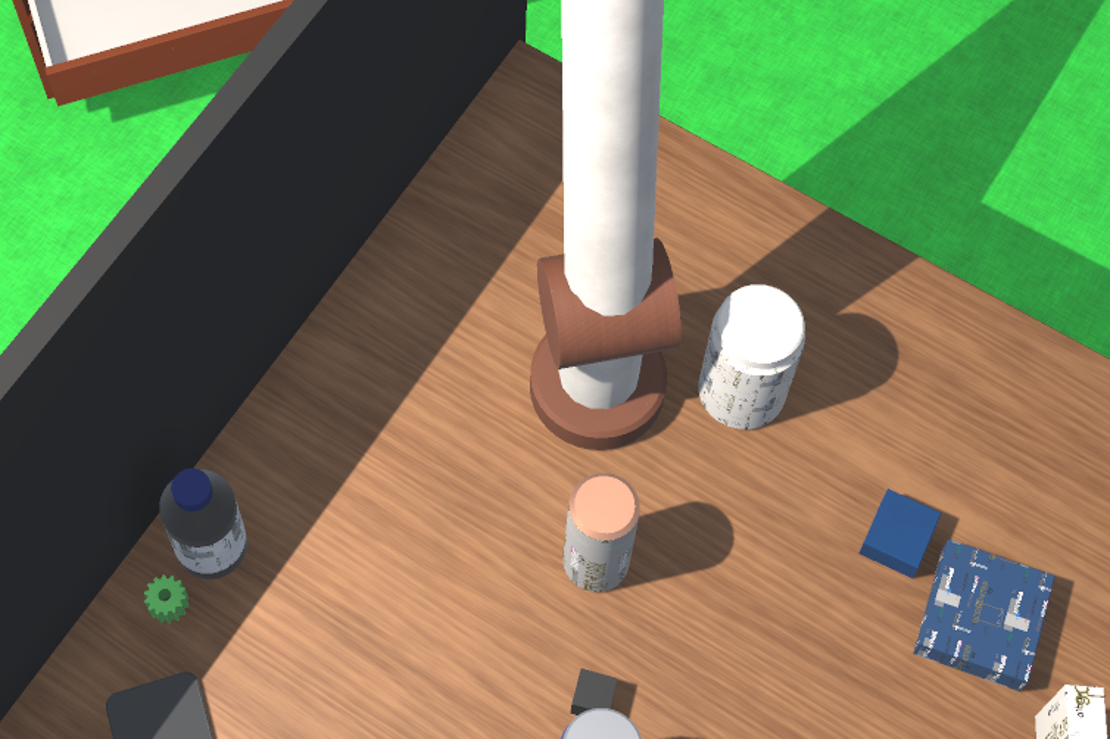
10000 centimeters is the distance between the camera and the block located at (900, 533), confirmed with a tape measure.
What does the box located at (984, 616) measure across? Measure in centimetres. The box located at (984, 616): about 9 centimeters.
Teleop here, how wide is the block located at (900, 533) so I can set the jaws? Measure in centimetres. I'd estimate 4 centimeters.
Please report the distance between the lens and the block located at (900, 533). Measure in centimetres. It looks closer to 161 centimeters, so I'd double-check that 10000 centimeters.
